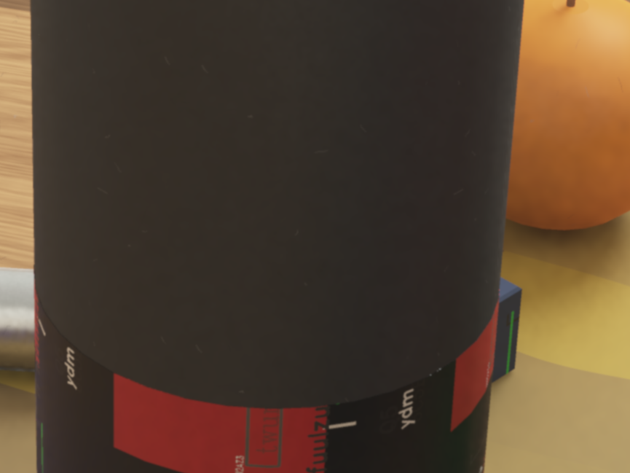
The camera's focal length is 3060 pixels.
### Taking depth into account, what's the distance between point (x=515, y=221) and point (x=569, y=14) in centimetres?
6.7 centimetres.

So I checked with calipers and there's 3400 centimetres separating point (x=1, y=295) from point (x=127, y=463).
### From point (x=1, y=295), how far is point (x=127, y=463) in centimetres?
Roughly 24.5 centimetres. The 3400 centimetres figure must have the wrong number or unit.

